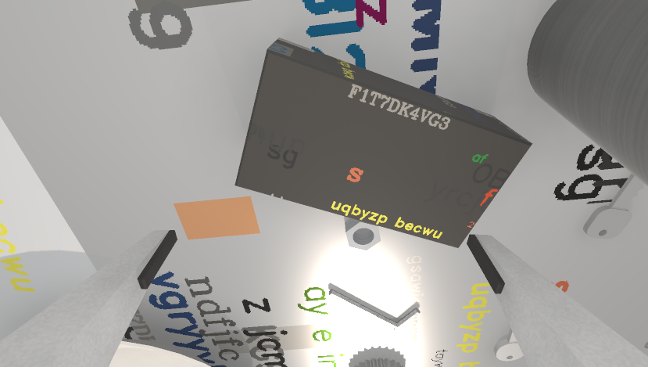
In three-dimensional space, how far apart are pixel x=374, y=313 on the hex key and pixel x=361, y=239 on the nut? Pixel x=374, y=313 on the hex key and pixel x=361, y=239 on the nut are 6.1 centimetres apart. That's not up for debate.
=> 6.1 centimetres.
